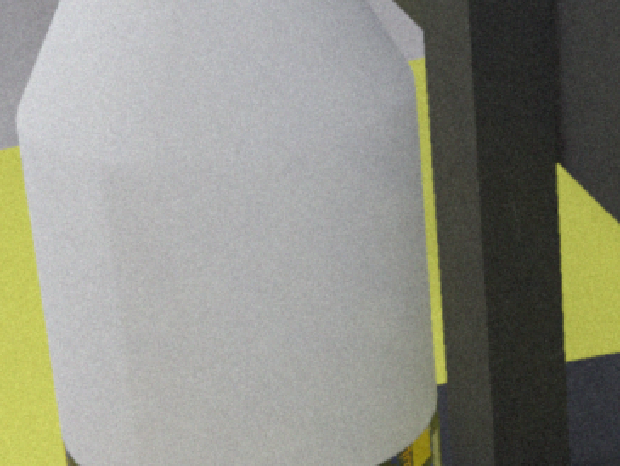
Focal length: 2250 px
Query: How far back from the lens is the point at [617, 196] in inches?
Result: 25.3
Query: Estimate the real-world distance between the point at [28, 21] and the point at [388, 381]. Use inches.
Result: 123.9
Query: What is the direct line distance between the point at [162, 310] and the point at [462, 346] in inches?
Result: 11.1
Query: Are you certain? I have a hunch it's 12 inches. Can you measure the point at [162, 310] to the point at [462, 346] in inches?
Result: 11.1
